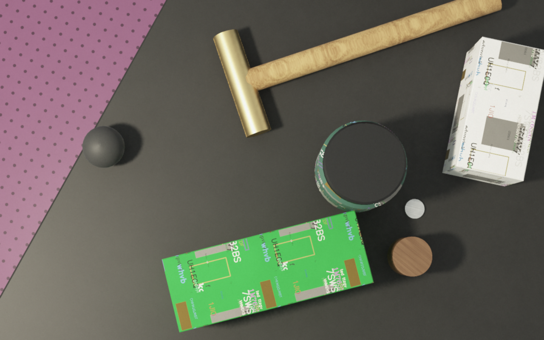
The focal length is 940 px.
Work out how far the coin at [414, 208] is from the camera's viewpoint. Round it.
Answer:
The camera is 98 centimetres from the coin at [414, 208].
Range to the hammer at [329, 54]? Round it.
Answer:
Approximately 97 centimetres.
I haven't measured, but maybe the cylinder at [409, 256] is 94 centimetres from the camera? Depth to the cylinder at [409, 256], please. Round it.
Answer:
Around 93 centimetres.
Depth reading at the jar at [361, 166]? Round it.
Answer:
Roughly 88 centimetres.
